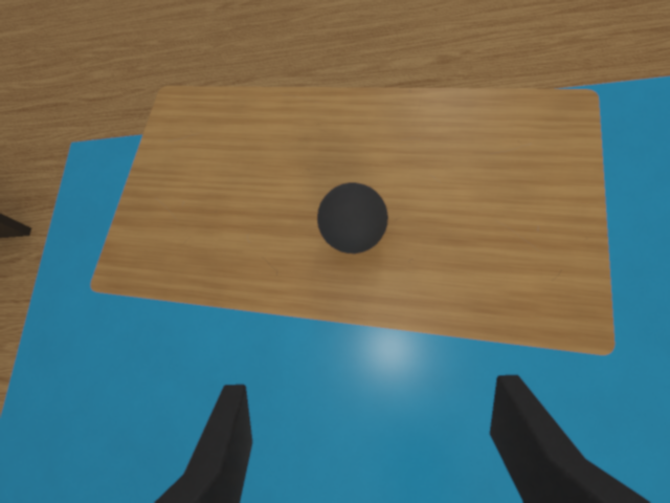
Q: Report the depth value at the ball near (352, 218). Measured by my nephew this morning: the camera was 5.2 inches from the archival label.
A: 14.1 inches
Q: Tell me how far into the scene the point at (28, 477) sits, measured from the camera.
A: 15.4 inches
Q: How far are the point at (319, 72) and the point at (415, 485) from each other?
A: 59.1 inches
